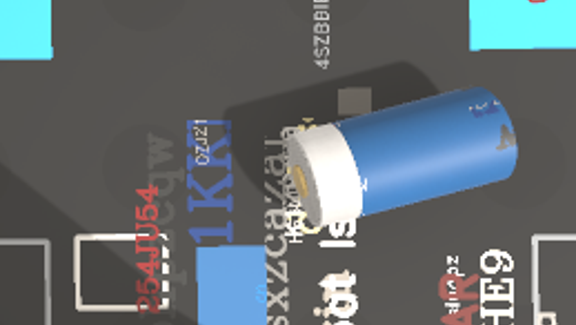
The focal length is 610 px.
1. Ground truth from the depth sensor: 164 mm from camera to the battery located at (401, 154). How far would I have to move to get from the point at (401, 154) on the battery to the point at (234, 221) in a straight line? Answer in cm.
5 cm
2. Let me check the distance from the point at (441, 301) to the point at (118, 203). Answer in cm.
9.7 cm
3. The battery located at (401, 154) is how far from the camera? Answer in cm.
16.4 cm
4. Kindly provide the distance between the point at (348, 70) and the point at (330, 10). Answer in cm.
1.8 cm
